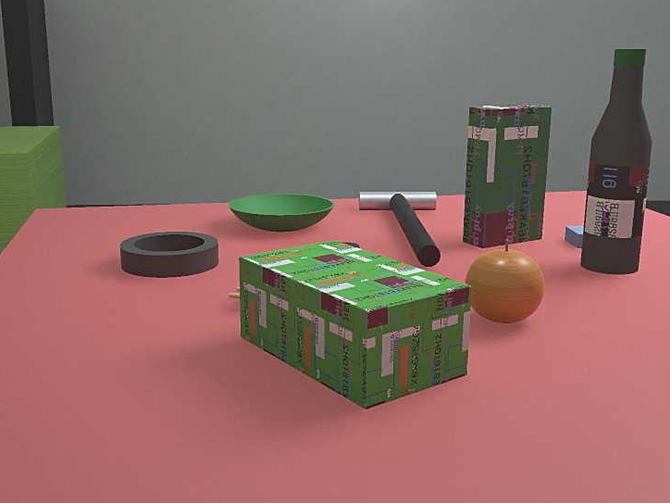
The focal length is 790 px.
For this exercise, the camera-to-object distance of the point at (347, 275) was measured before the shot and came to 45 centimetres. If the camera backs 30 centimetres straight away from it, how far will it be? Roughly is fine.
75 centimetres
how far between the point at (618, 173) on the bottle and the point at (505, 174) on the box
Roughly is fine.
11 centimetres
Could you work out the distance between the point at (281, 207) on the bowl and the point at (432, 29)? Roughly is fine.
252 centimetres
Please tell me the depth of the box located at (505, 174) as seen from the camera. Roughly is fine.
71 centimetres
